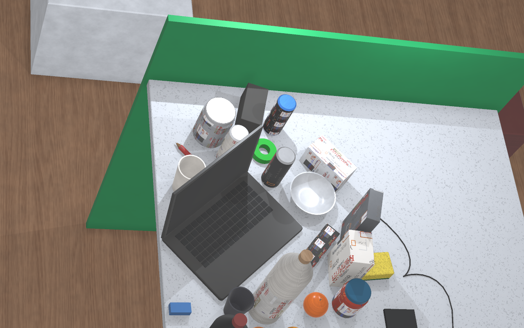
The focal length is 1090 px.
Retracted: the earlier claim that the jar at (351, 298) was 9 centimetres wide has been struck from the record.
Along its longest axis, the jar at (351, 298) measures 11 centimetres.
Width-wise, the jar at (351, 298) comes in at 7 centimetres.
